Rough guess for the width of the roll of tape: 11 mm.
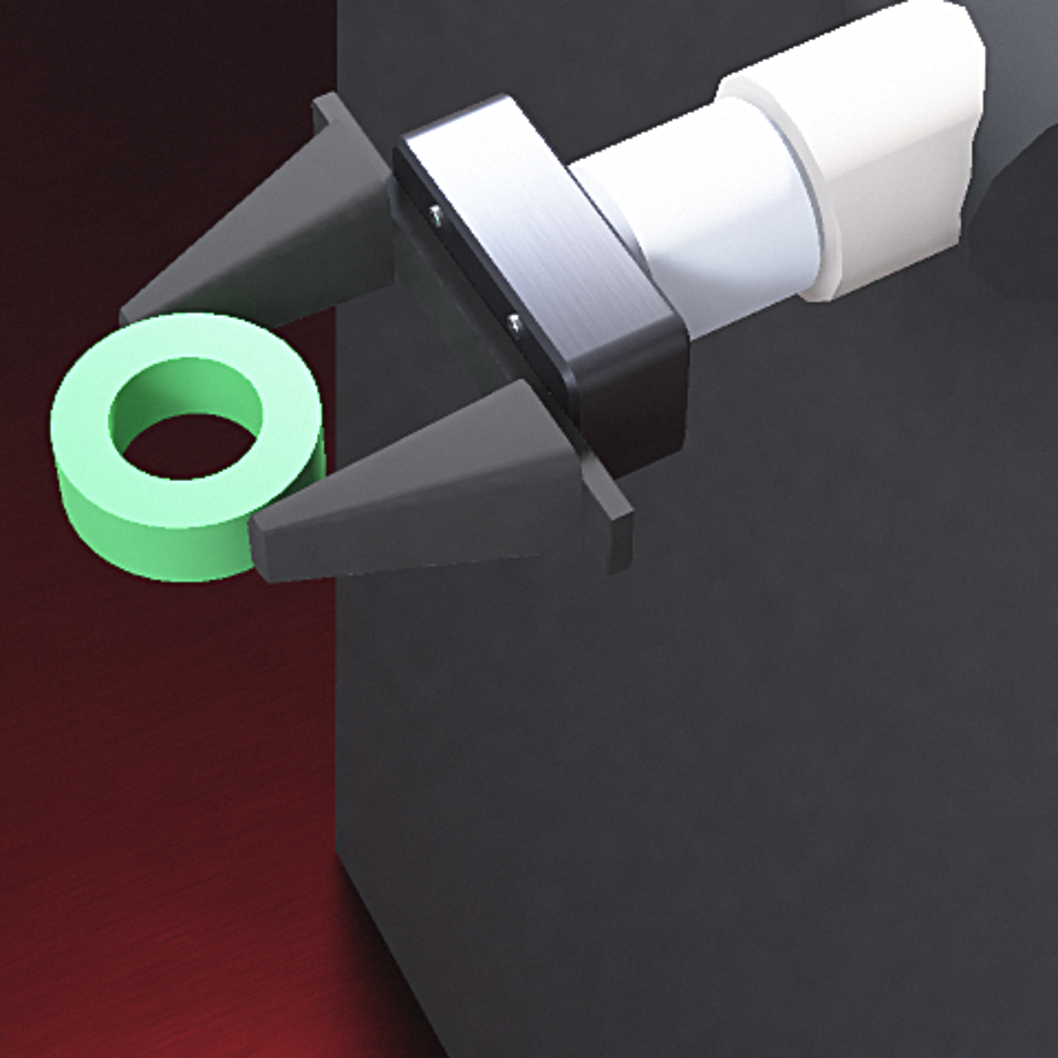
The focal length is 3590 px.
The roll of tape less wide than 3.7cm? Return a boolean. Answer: False
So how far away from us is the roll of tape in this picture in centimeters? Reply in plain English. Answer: In camera coordinates, the roll of tape has a depth of 75.1cm.
